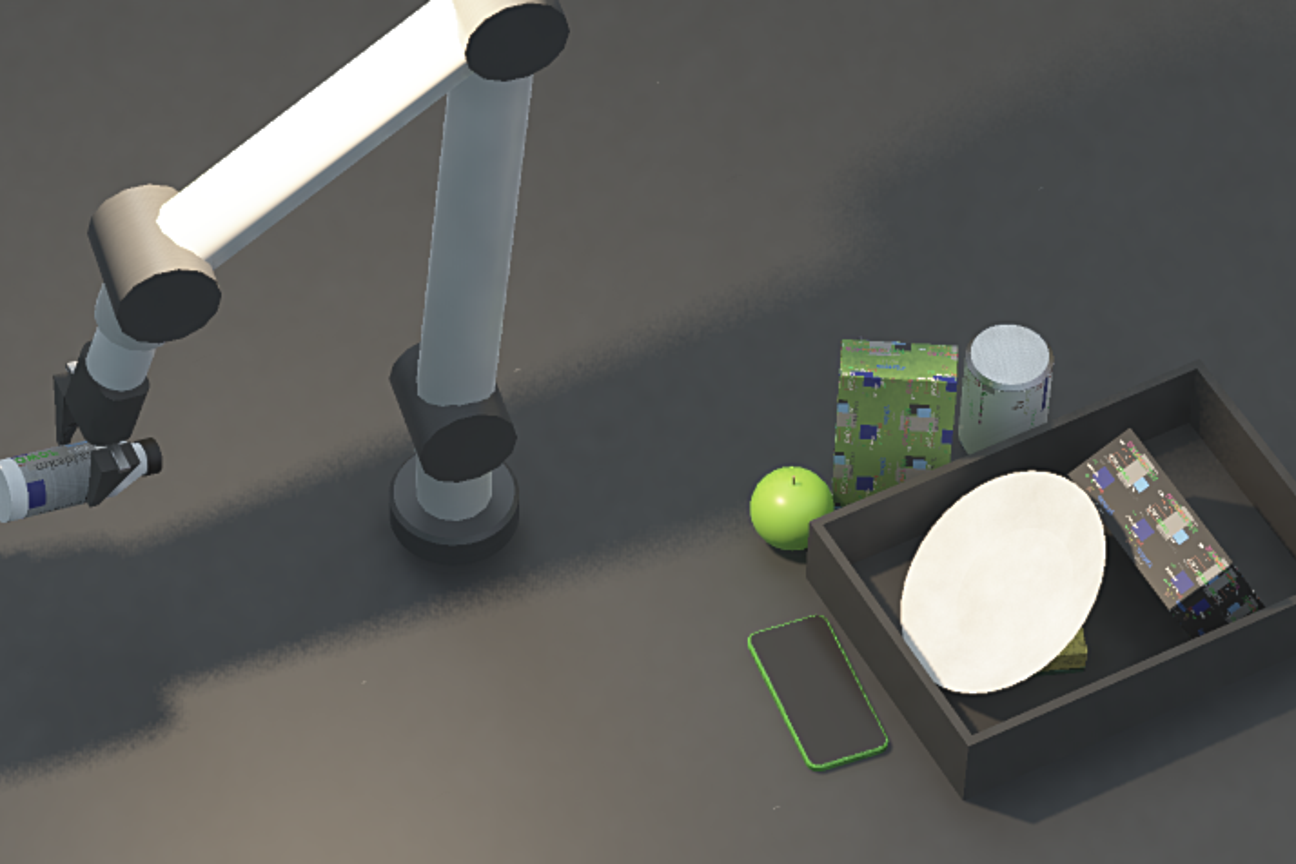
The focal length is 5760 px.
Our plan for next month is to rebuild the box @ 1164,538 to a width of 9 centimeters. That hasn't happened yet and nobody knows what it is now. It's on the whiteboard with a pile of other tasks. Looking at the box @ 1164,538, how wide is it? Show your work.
Depth: about 470.8 cm
Endpoints: (1135, 564), (1197, 517)
Apparent size = sqrt((1197 - 1135)^2 + (564 - 517)^2) = 78 px
Physical size = depth * apparent size / focal length = 470.8 * 78 / 5760 = 6.4 cm
